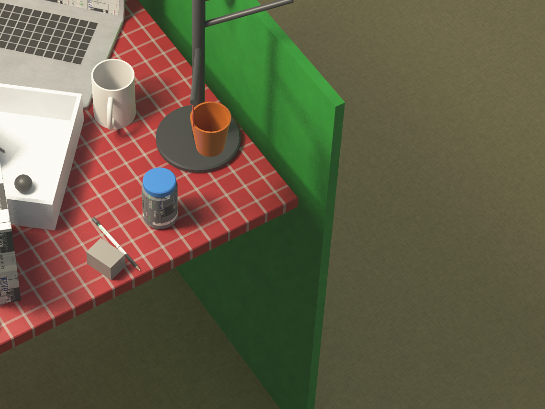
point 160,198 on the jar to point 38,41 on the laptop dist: 0.5m
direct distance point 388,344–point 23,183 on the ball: 1.2m
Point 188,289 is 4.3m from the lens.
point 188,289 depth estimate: 4.3m
